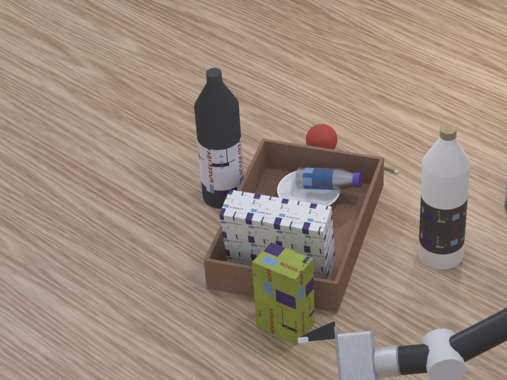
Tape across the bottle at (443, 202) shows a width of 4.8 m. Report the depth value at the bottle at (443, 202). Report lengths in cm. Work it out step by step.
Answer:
4.8 m can't be right, so I'll go by the picture.
Physical span ≈ 8.6 cm
Opposite edges: (421, 195), (467, 197)
Span in pixels = √((467 - 421)² + (197 - 195)²) = 46 px
Focal length ≈ 1360 px
Distance from the camera = focal length · physical span / span in pixels = 1360 · 8.6 / 46 = 254.3 cm
